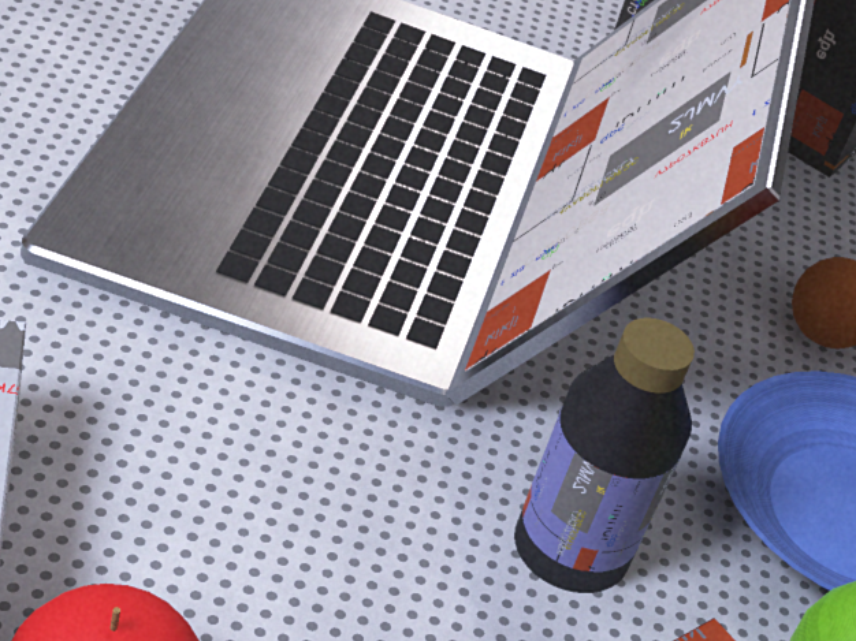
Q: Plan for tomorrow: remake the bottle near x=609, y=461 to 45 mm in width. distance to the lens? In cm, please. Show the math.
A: Actual span ≈ 5.2 cm
Edges: (553, 431), (670, 478)
Span in pixels = √((670 − 553)² + (478 − 431)²) = 126 px
Focal length ≈ 1730 px
Depth = focal length × actual span ÷ span in pixels = 1730 × 5.2 ÷ 126 = 71.4 cm
